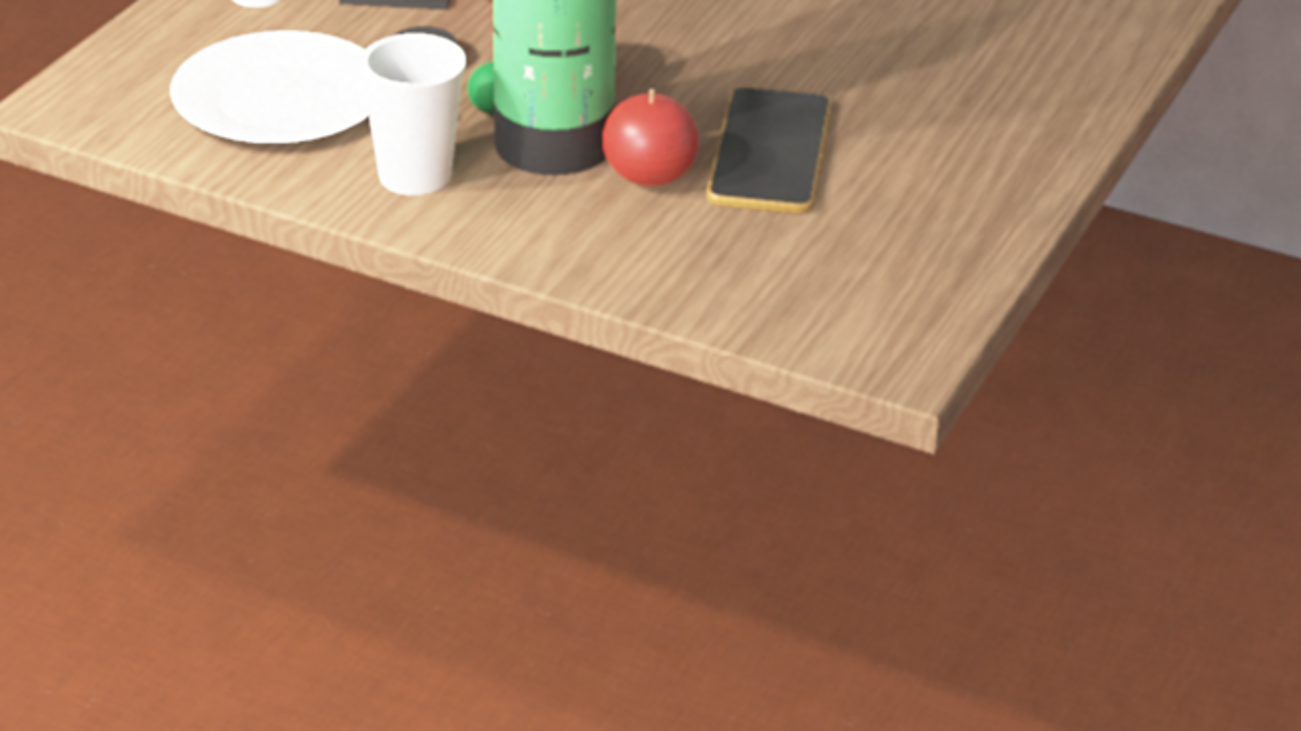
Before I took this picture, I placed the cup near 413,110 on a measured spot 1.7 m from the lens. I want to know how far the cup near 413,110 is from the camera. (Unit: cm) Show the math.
Distance ≈ 170.0 cm, as given
So the depth is 170.0 cm.
